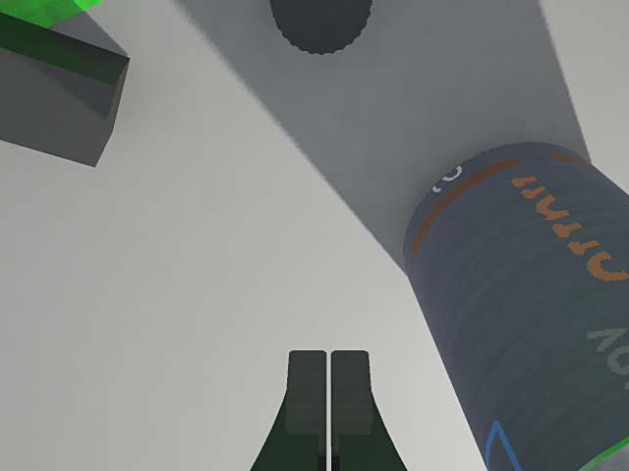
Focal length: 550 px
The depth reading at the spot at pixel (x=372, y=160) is 17.8 cm.
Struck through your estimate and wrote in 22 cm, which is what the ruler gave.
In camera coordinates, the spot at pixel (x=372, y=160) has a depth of 22 cm.
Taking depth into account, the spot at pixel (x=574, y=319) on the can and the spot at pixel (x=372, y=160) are 10.3 cm apart.
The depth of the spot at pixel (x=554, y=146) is 21.6 cm.
